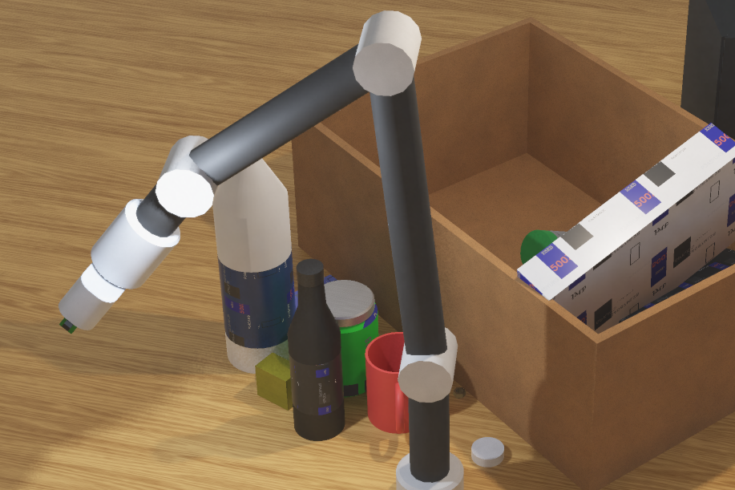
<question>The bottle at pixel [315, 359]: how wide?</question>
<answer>0.06 m.</answer>
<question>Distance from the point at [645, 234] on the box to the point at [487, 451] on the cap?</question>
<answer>0.31 m.</answer>
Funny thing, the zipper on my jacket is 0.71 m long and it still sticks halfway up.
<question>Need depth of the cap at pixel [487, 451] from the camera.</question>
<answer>1.98 m.</answer>
